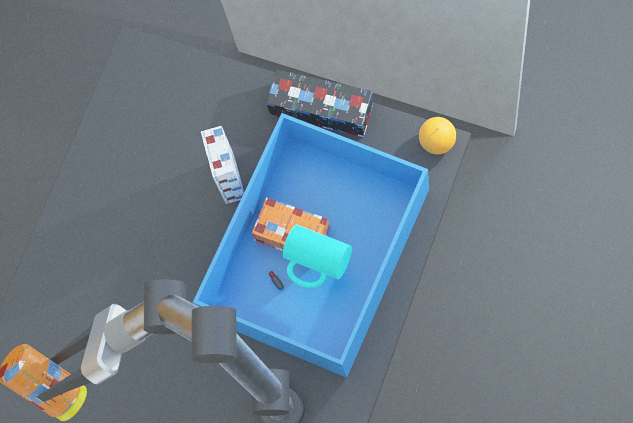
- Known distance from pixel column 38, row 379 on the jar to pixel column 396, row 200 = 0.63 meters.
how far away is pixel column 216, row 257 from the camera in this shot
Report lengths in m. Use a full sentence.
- Pixel column 216, row 257 has a depth from the camera of 2.1 meters.
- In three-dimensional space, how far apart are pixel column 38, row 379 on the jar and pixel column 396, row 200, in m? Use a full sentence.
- Going straight from pixel column 38, row 379 on the jar to pixel column 396, row 200 covers 0.63 meters.
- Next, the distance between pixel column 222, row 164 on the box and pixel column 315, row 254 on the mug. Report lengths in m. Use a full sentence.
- The vector from pixel column 222, row 164 on the box to pixel column 315, row 254 on the mug has a length of 0.19 meters.
